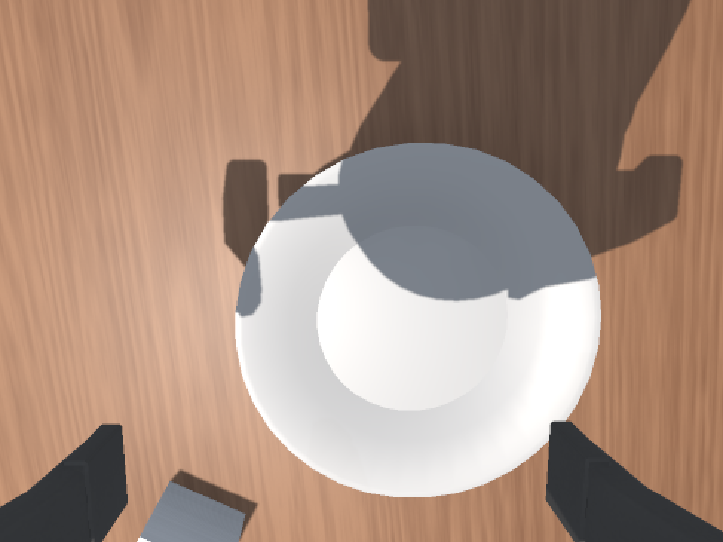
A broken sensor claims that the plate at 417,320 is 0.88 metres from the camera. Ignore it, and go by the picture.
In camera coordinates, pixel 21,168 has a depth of 0.202 metres.
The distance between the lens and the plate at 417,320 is 0.219 metres.
